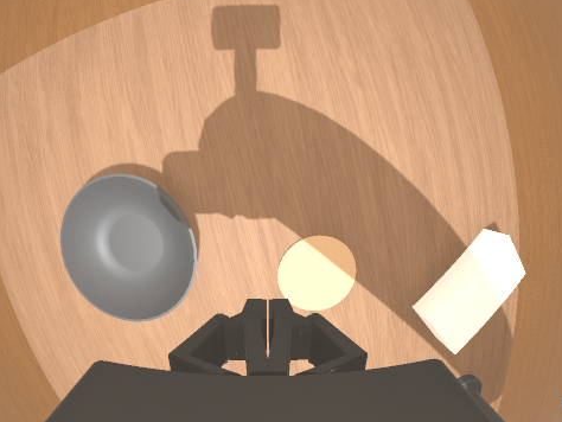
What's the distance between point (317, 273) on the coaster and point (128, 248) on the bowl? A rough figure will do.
Straight line: 23 cm.
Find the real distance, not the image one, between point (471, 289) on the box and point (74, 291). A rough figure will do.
It comes to 52 cm.
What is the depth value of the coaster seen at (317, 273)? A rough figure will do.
Its depth is about 36 cm.
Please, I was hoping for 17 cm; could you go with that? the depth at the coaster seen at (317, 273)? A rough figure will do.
Approximately 36 cm.
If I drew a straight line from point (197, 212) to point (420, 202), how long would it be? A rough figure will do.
Roughly 28 cm in a straight line.
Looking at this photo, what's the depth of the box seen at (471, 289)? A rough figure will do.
The camera is 33 cm from the box seen at (471, 289).
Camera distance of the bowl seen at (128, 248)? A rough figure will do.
It's 34 cm away.
